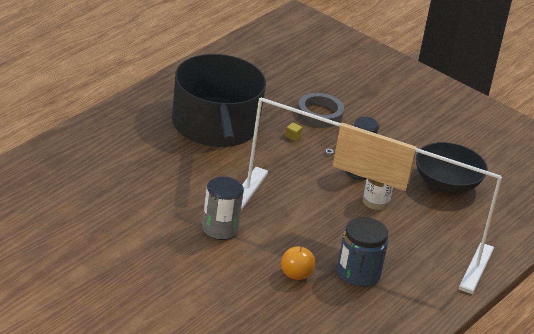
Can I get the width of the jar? 9 centimeters
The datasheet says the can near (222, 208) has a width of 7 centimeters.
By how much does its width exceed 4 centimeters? 3 centimeters
